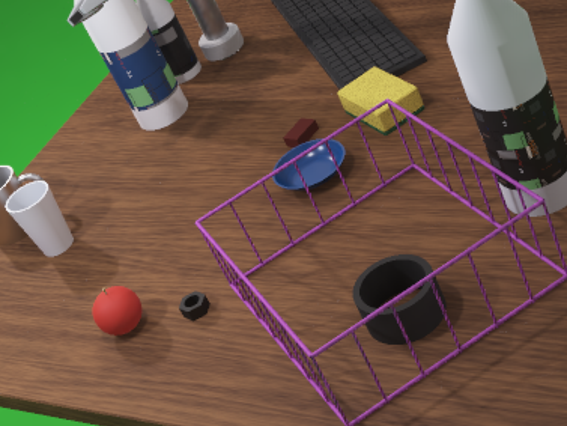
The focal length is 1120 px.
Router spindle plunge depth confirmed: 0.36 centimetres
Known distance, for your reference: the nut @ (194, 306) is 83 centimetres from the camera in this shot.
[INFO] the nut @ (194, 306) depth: 83 centimetres.
